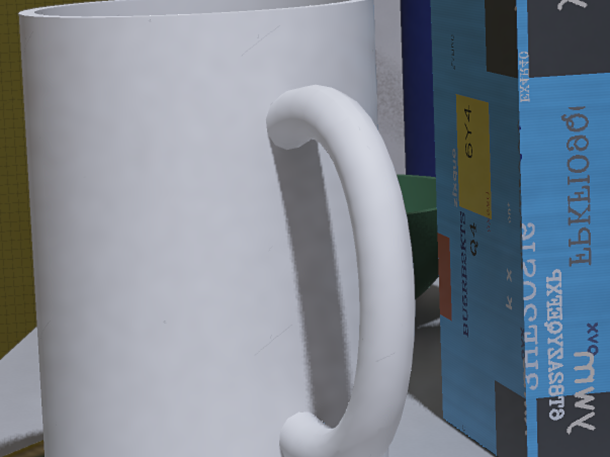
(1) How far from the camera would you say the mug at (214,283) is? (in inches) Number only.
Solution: 18.3
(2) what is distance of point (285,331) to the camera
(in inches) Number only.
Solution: 18.5
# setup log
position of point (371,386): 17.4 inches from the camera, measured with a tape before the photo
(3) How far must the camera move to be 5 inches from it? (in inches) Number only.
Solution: 12.4
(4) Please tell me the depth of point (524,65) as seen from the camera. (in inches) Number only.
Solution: 20.8
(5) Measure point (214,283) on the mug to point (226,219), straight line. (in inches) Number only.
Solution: 0.5
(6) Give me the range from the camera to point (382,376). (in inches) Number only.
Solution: 17.4
